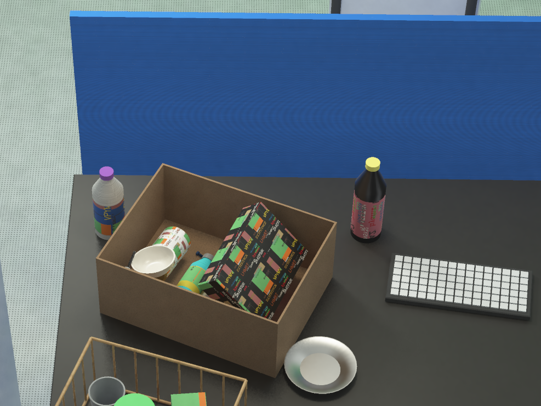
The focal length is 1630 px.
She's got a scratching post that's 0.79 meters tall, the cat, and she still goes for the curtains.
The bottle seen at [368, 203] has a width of 0.06 meters.
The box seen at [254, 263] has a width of 0.16 meters.
